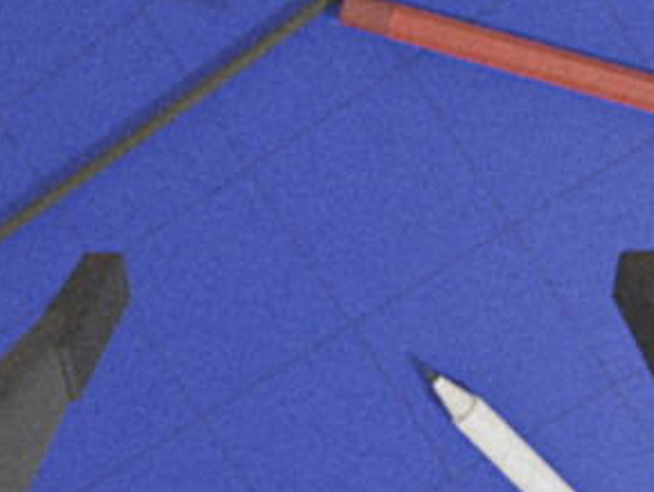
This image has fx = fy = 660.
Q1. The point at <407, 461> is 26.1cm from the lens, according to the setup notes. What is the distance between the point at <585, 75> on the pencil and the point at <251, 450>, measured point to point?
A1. 18.3cm

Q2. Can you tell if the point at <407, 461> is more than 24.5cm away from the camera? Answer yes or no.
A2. Yes

